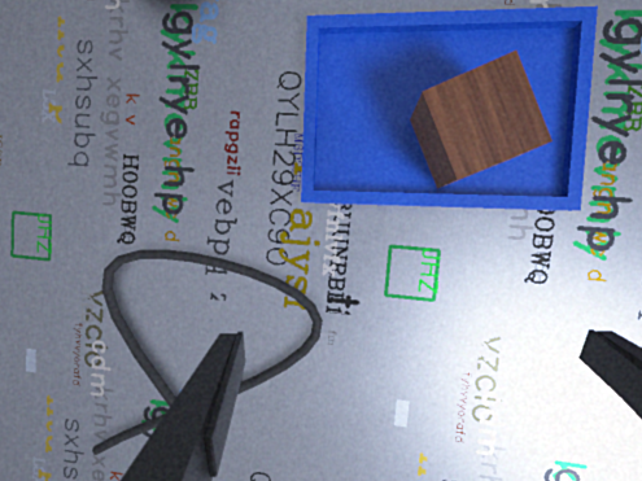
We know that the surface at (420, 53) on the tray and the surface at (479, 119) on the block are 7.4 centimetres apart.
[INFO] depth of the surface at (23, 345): 26 centimetres
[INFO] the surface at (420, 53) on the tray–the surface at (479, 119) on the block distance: 7.4 centimetres
